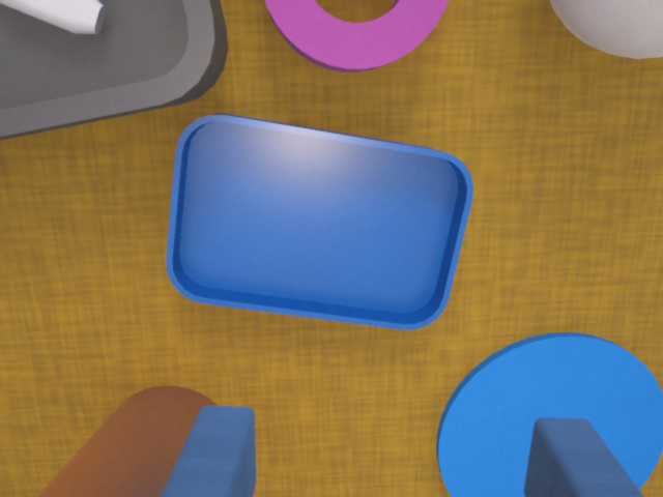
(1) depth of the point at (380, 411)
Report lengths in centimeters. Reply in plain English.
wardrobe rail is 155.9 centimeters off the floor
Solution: Approximately 21.5 centimeters.
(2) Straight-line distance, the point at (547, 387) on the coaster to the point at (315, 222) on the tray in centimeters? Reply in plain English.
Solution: They're about 11.7 centimeters apart.
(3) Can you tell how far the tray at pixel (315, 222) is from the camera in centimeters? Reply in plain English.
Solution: Approximately 18.8 centimeters.
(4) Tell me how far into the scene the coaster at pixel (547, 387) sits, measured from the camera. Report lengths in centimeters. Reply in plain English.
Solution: Around 21.1 centimeters.
